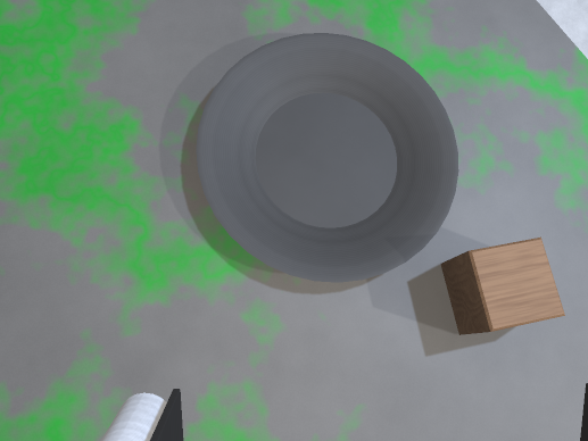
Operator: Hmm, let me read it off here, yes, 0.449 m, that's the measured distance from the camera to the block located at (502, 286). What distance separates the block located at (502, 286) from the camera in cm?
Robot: 44.9
